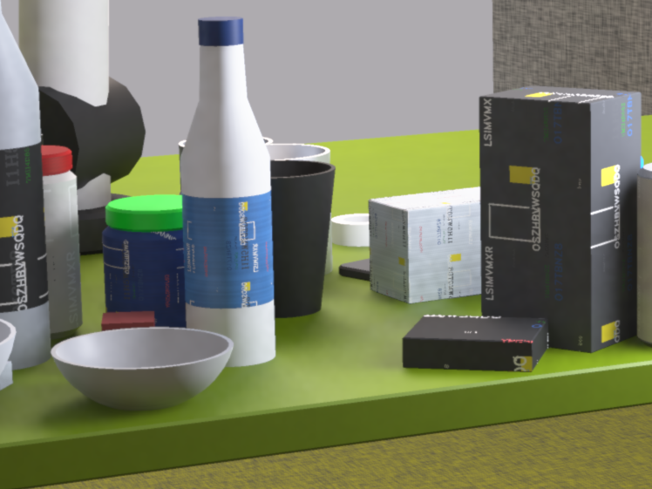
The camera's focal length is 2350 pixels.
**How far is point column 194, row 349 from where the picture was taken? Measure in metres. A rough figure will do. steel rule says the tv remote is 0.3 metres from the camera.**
1.5

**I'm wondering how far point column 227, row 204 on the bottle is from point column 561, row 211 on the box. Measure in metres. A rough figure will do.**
0.2

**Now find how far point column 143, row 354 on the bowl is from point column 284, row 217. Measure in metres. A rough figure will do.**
0.2

